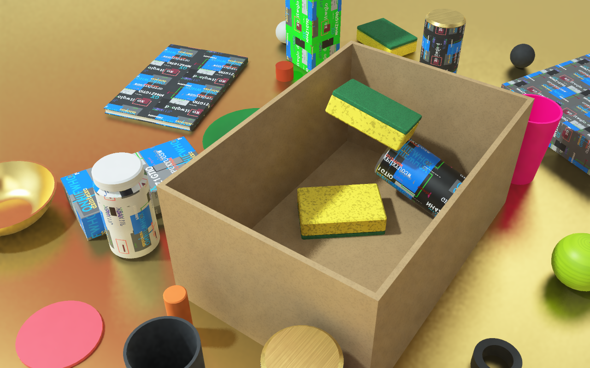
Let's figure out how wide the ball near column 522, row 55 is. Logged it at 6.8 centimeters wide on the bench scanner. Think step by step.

Actual size ≈ 6.8 cm (from the question)
There's nothing to calculate: the width is 6.8 cm.
